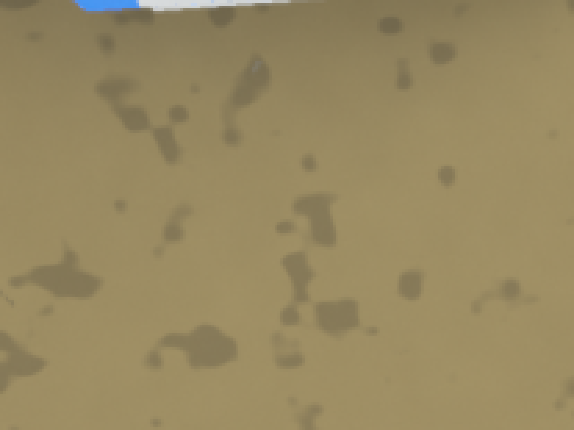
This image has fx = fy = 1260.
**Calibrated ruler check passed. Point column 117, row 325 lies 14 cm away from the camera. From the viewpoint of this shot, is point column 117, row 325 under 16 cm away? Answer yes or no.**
Yes.

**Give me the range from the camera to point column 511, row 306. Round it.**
~14 cm.

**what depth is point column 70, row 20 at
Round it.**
~12 cm.

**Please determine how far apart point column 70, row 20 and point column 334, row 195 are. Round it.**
~3 cm.

